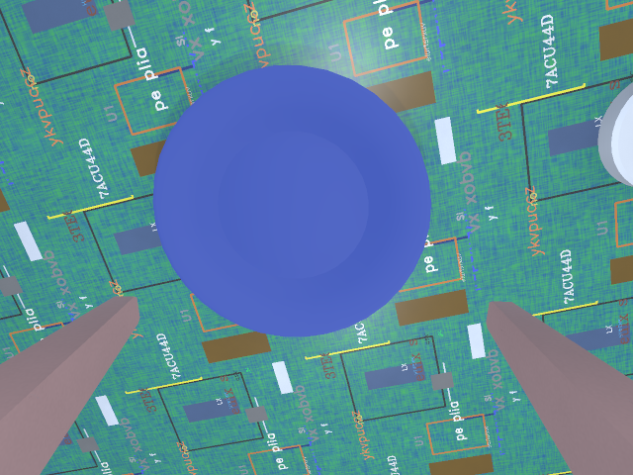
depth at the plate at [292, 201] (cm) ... 35.5
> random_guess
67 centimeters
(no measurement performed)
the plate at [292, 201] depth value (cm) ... 35.5
